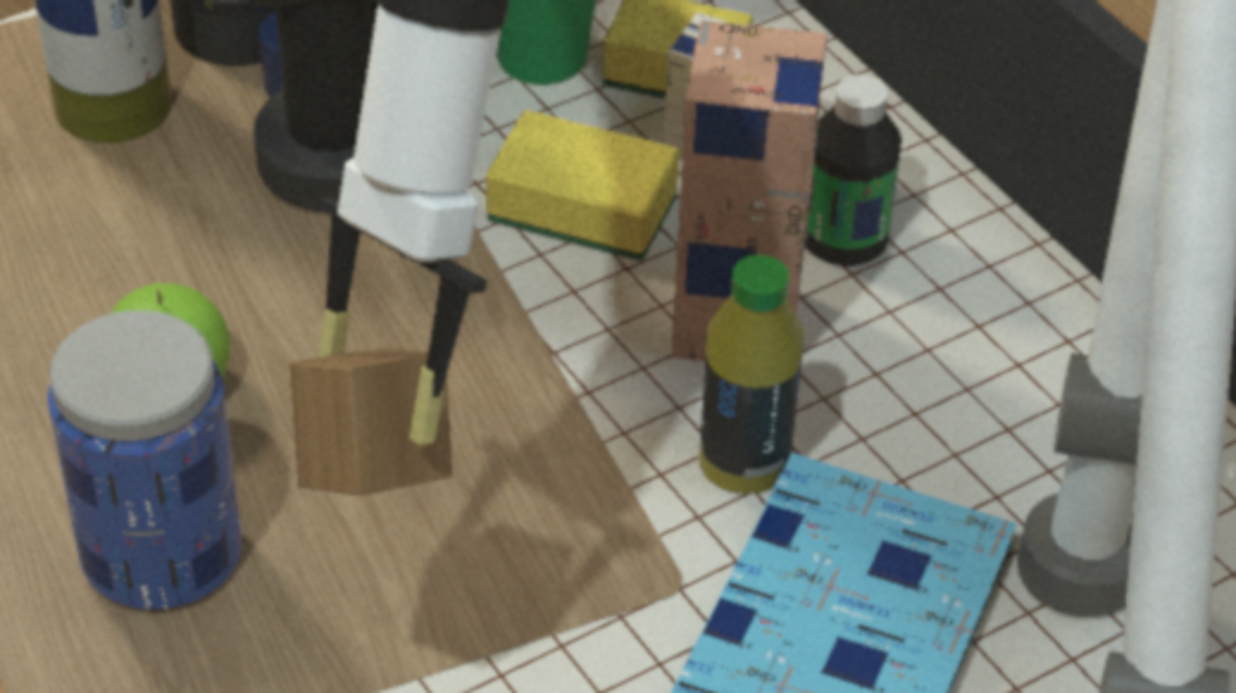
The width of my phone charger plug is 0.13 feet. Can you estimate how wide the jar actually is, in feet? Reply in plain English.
Maybe 0.3 feet.
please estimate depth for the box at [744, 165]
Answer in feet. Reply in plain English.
Roughly 4.8 feet from the viewpoint.
